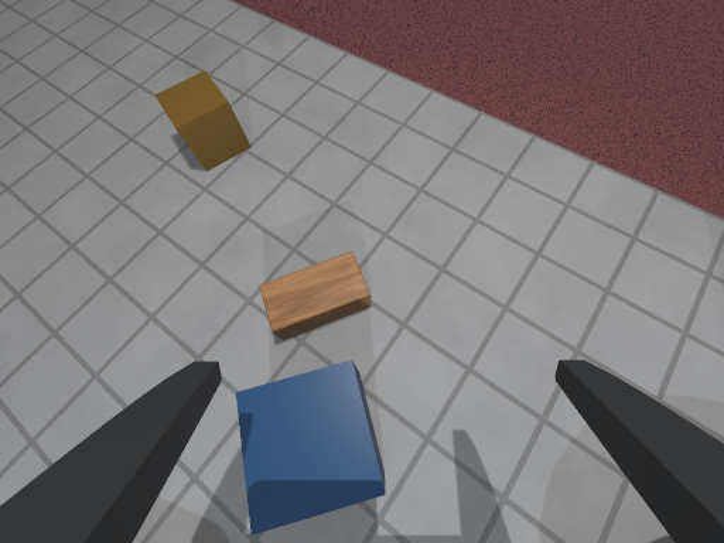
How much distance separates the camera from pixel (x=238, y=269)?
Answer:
24.6 centimeters
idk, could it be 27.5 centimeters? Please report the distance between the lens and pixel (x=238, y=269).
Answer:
24.6 centimeters
